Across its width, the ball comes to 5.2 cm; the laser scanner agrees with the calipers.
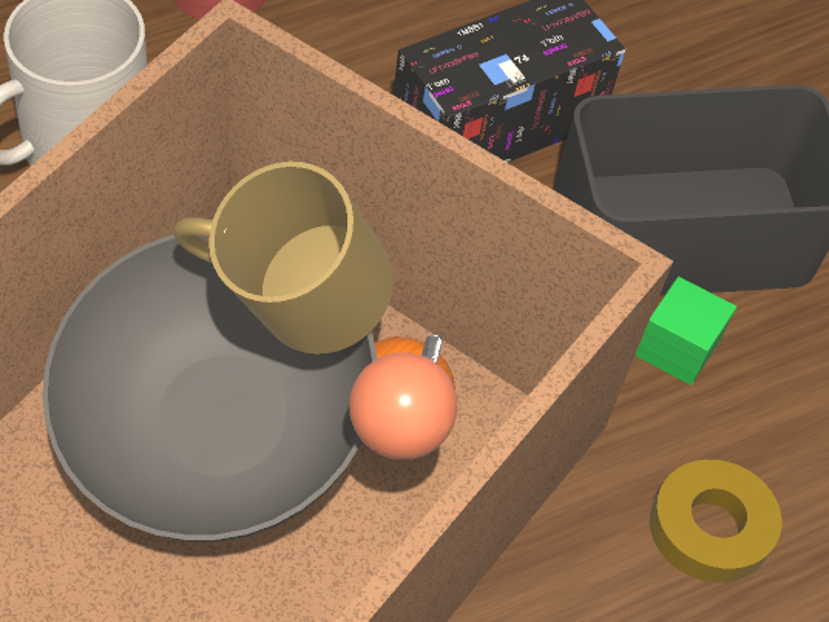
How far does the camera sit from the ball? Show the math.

True size = 5.2 cm (as stated)
Edge pixels: (349, 405), (456, 405)
Apparent size = 456 - 349 = 107 px
Focal length ≈ 1530 px
Depth = focal length · true size / apparent size = 1530 · 5.2 / 107 = 74.4 cm
